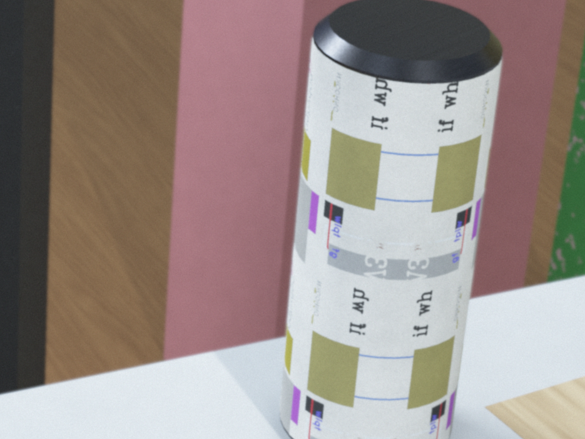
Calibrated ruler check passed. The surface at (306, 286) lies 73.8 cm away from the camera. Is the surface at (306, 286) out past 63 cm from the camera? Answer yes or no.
yes

